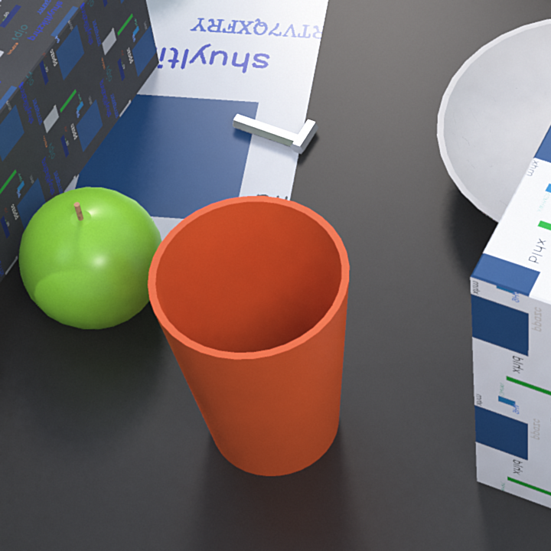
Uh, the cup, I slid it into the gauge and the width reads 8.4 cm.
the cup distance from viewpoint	100.2 cm
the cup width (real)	8.4 cm
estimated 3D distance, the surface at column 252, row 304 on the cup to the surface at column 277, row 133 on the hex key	15.3 cm
